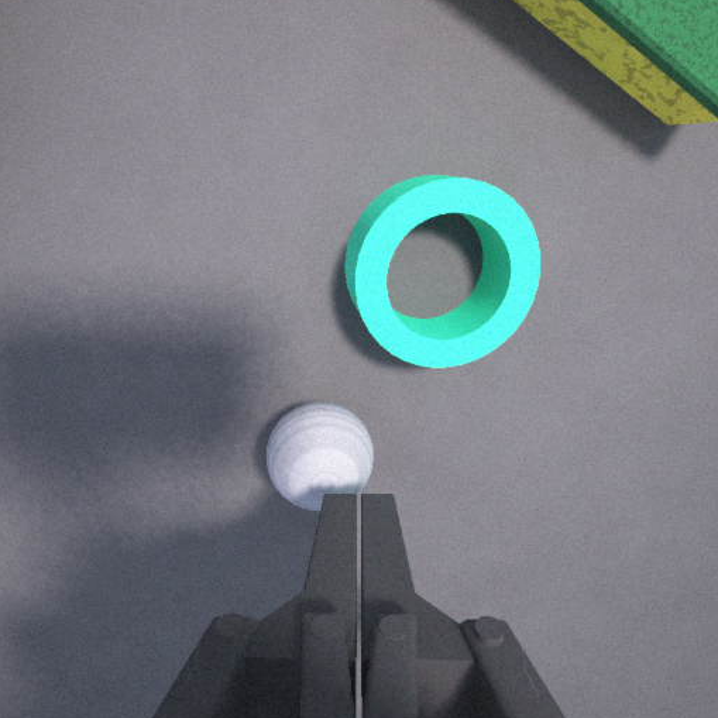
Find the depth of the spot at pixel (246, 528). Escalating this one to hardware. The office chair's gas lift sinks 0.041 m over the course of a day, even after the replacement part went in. 0.173 m
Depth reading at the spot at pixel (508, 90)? 0.138 m
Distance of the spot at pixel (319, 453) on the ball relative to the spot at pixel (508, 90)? 0.104 m
